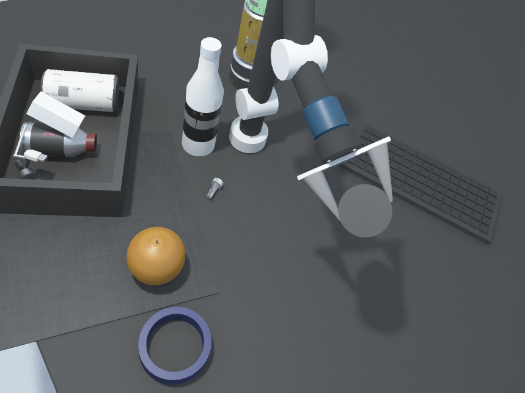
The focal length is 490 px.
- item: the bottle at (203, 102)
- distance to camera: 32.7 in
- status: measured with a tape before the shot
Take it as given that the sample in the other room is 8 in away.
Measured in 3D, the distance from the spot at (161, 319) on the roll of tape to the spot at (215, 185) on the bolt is 10.2 in.
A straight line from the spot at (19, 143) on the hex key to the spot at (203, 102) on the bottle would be 12.2 in long.
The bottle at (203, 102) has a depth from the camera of 32.7 in.
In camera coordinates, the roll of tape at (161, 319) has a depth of 28.5 in.
